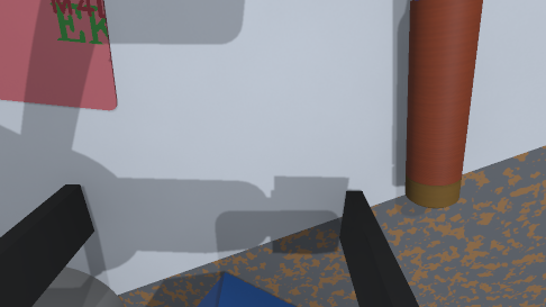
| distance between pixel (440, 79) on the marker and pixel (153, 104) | 9.1 centimeters. |
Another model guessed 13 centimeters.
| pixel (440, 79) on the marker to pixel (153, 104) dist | 9.1 centimeters. |
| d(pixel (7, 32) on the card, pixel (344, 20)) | 10.8 centimeters. |
